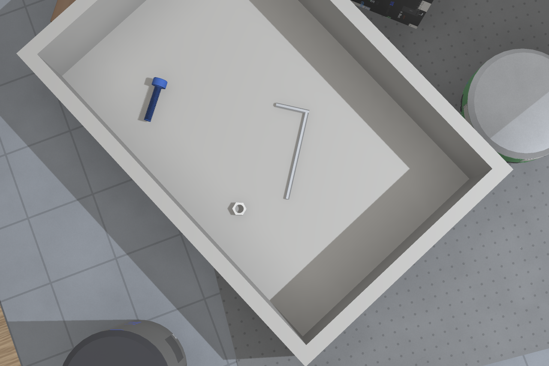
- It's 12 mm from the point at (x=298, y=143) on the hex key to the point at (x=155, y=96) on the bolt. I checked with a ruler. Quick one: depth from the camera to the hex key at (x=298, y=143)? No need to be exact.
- 68 cm
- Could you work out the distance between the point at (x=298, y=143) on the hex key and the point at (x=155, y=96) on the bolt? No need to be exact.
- About 12 cm, going by the photo. Is 12 mm a typo?
